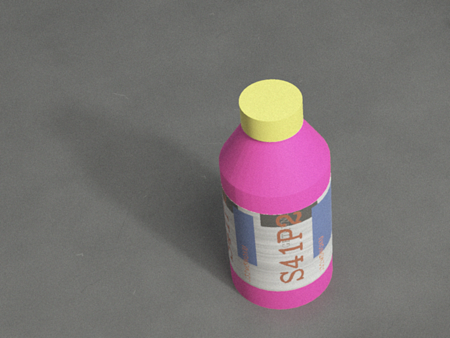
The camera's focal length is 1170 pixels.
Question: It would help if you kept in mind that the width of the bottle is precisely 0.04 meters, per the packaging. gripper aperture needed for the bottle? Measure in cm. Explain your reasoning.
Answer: True span ≈ 4.0 cm (from the question)
So the width is 4.0 cm.
